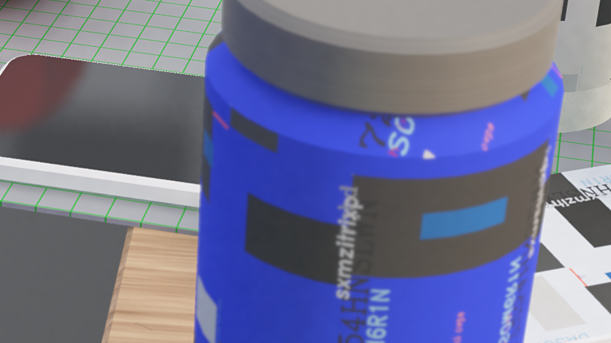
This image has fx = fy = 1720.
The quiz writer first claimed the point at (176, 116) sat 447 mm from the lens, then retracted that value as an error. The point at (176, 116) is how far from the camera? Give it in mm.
541

